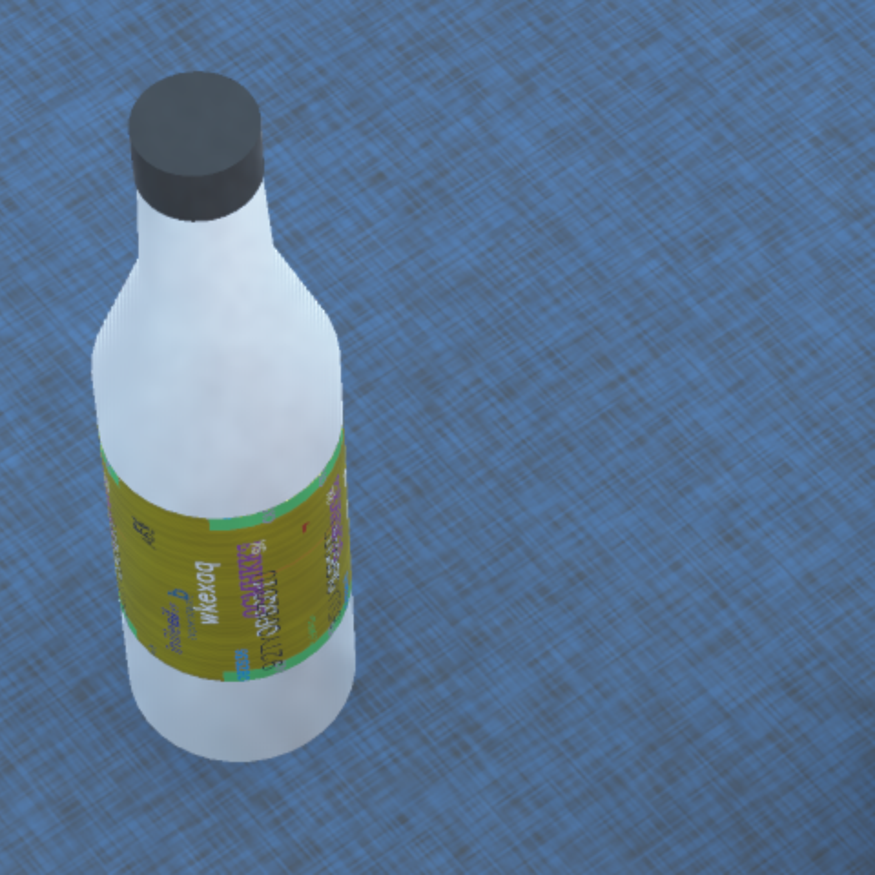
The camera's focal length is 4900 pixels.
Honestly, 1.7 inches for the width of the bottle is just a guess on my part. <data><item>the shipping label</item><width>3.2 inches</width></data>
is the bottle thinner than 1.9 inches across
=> no
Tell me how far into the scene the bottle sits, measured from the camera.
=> 45.7 inches
